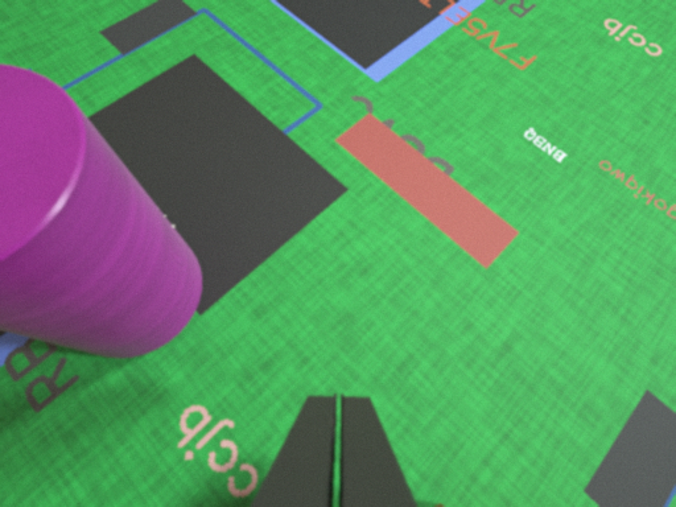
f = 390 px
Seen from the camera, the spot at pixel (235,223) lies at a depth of 15.3cm.
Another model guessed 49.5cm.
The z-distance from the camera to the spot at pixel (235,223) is 15.3cm.
